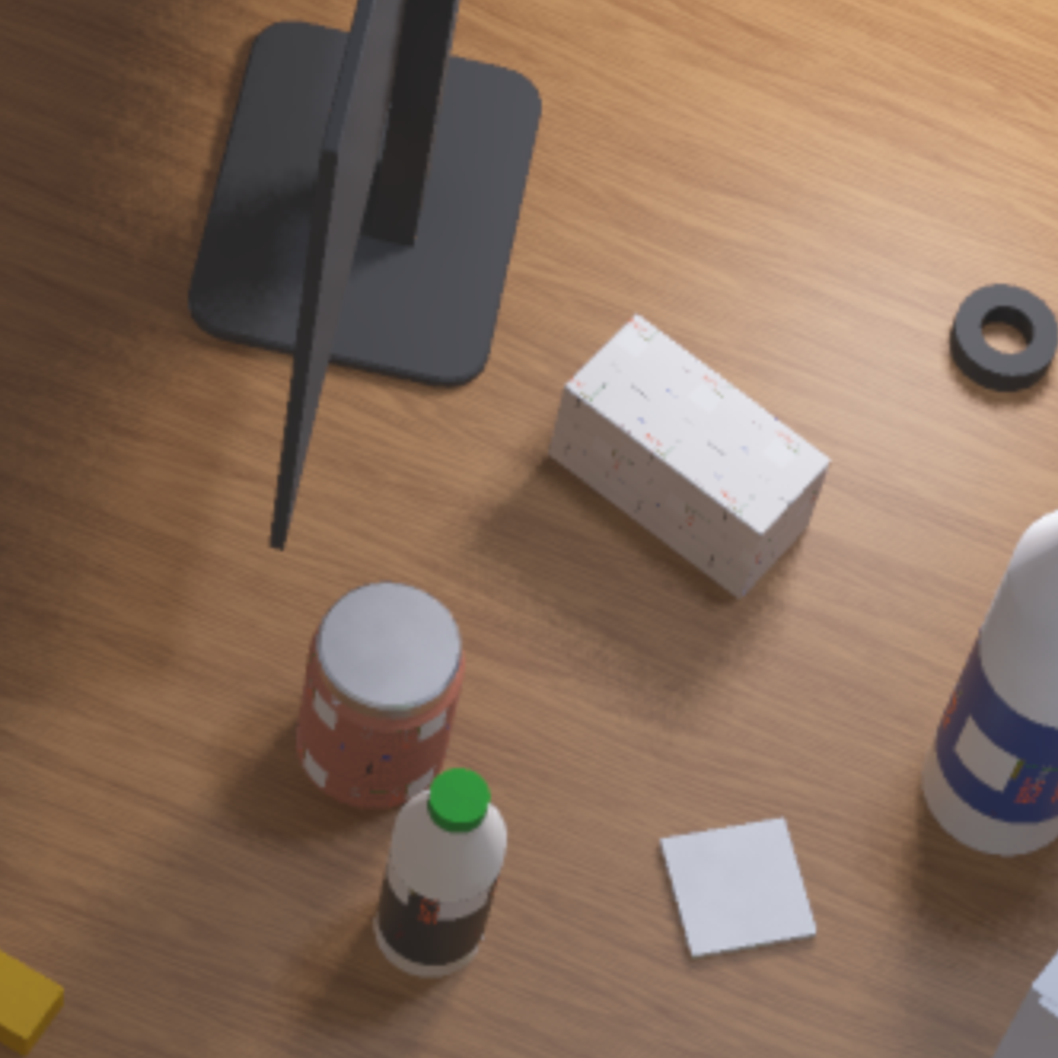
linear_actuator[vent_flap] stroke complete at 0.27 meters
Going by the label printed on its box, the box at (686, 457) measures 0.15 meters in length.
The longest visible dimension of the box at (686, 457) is 0.15 meters.
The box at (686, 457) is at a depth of 2.4 meters.
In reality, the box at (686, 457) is 0.09 meters wide.
